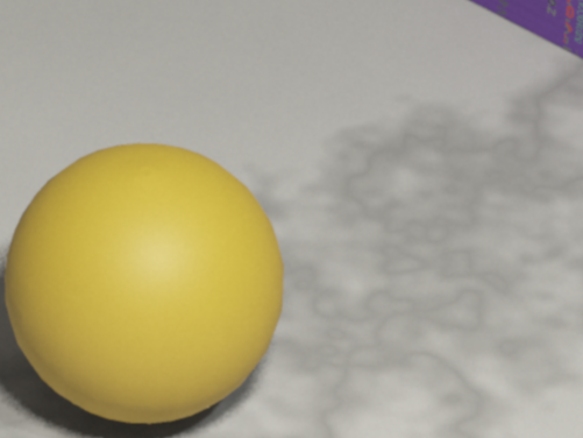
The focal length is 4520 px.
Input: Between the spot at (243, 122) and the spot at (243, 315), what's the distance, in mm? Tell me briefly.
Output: 138 mm or so.
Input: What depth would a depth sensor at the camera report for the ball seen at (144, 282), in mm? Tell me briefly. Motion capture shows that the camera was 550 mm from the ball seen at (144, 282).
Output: The stated value is 550 mm.
